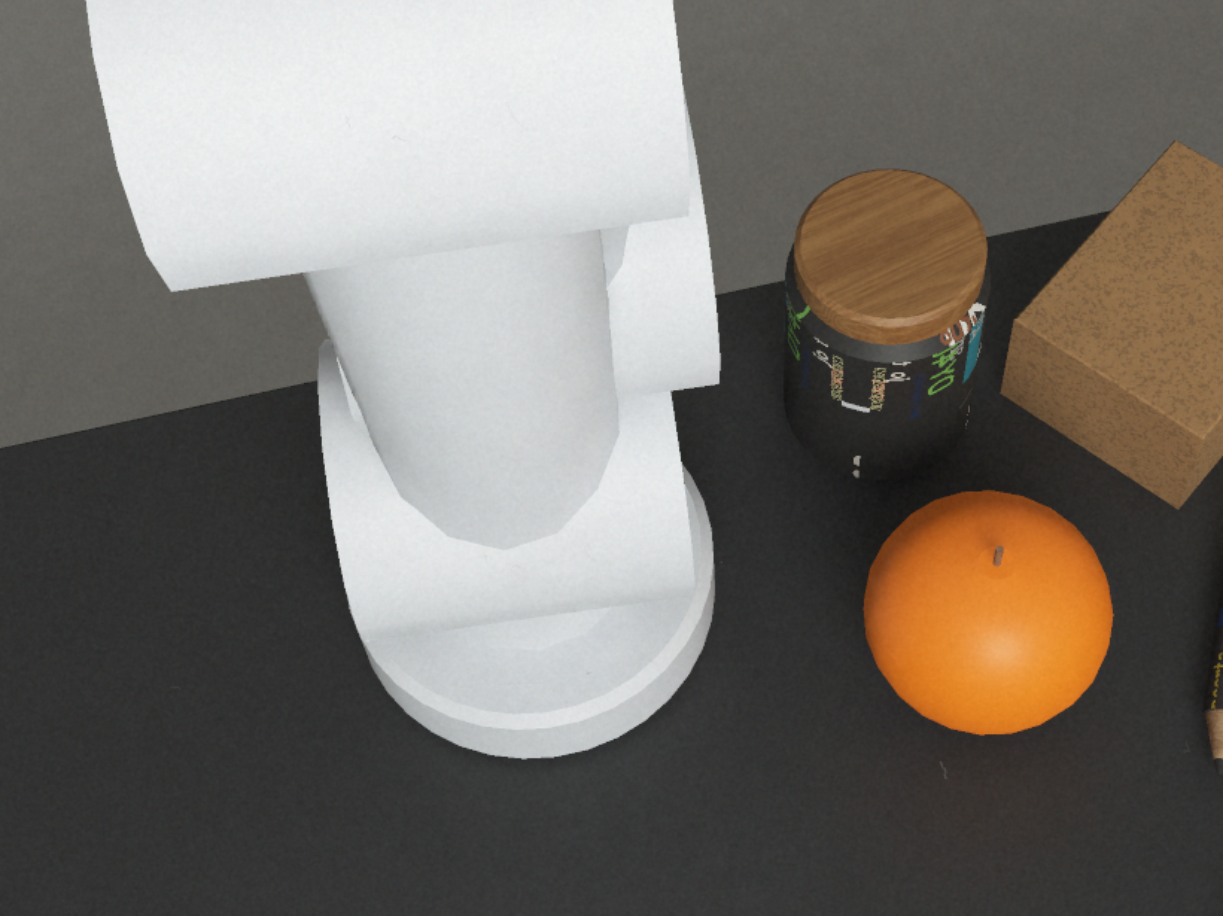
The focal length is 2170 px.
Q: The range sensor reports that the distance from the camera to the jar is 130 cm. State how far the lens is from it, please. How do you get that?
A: Distance from the camera = 130.0 cm, as given
No estimate is needed, so the answer is 130.0 cm.
